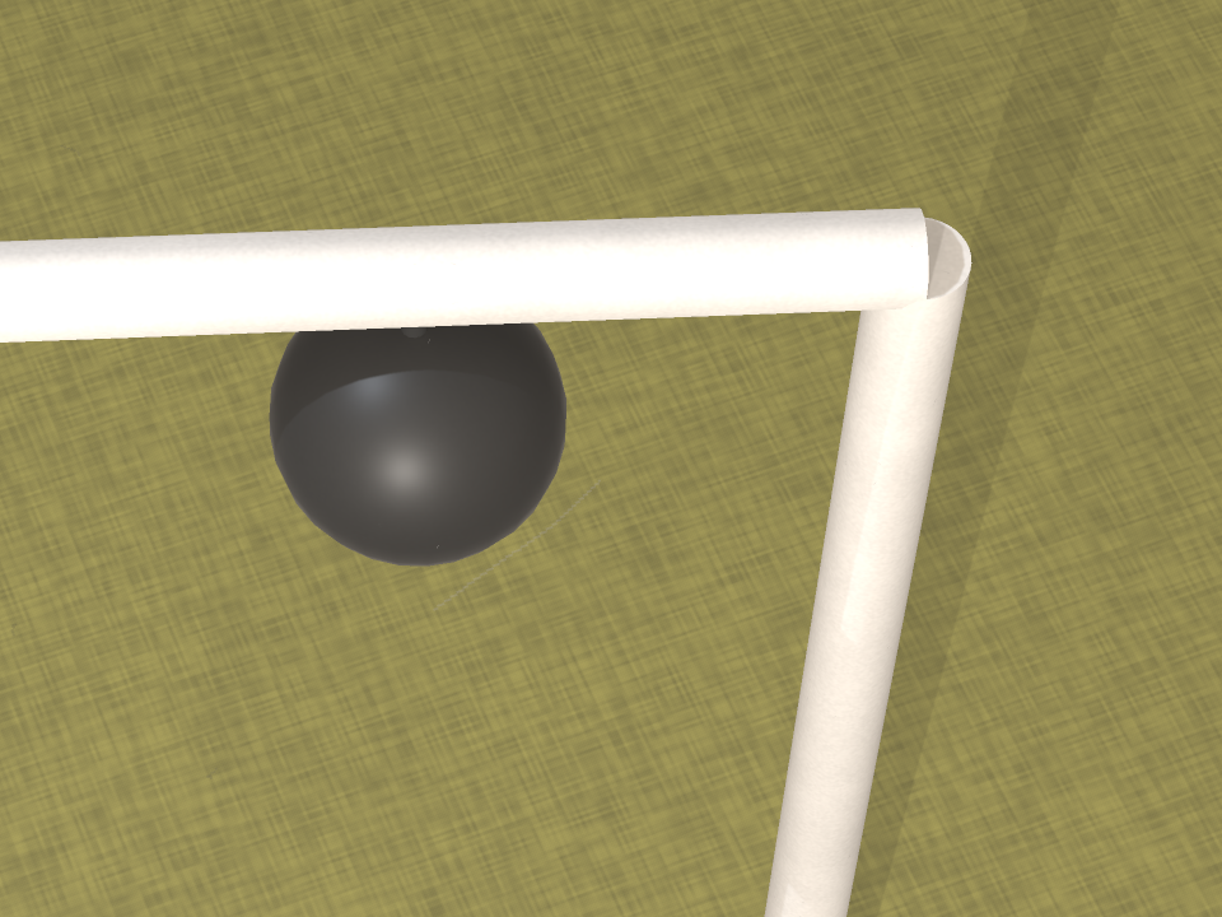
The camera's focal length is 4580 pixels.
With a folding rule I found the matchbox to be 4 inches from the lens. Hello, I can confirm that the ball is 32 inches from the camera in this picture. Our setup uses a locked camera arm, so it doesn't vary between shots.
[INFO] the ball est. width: 2.1 inches
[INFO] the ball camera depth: 32 inches
